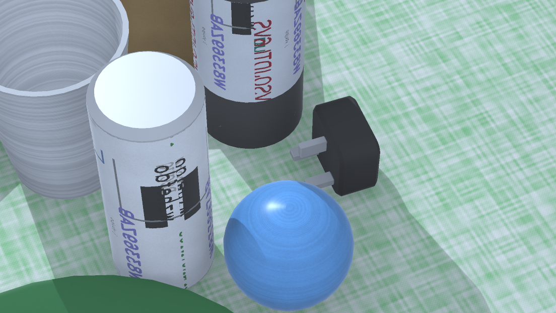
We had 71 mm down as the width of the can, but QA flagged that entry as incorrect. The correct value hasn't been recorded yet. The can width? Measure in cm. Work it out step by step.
Distance: about 63.8 cm
Edges: (98, 174), (209, 167)
Apparent size = sqrt((209 - 98)^2 + (174 - 167)^2) = 111 px
Focal length: about 1370 px
Physical size = distance * apparent size / focal length = 63.8 * 111 / 1370 = 5.2 cm
